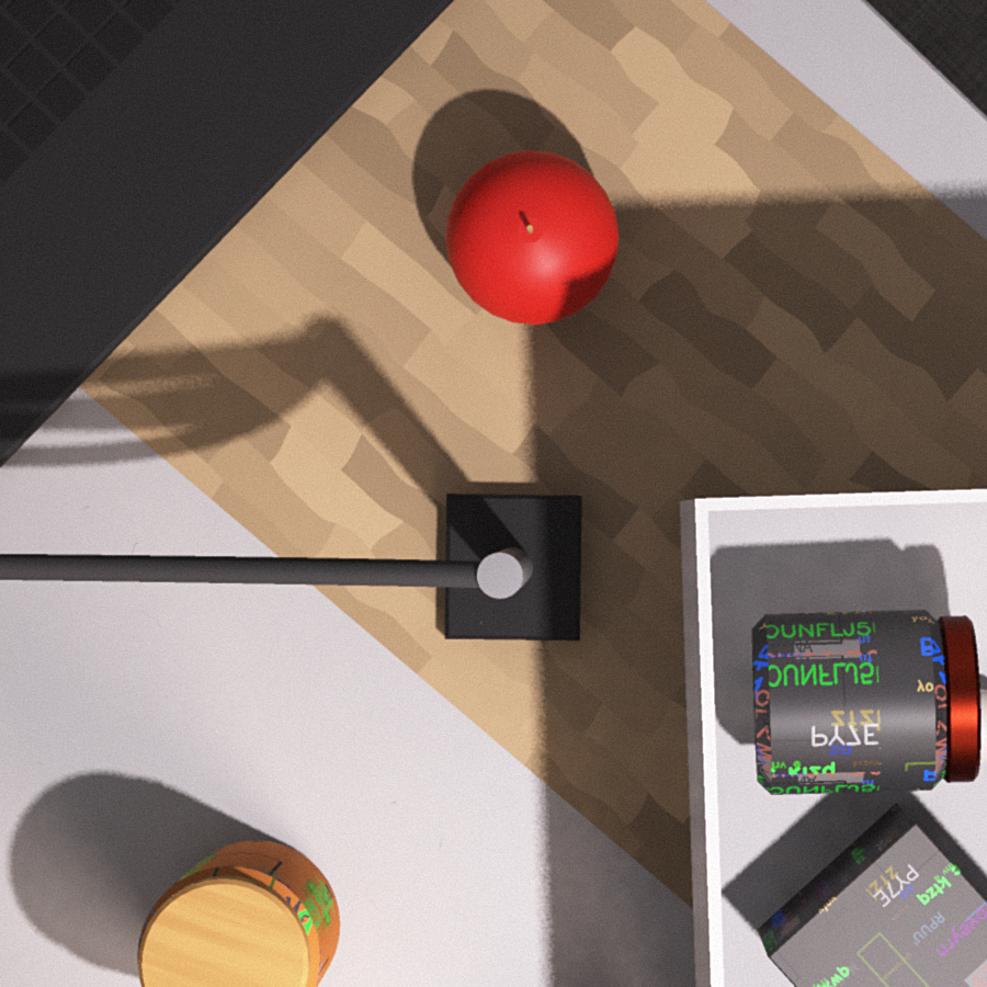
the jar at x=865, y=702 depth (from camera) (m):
1.25
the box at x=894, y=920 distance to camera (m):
1.26
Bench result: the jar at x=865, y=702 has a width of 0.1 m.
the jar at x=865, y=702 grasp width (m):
0.1
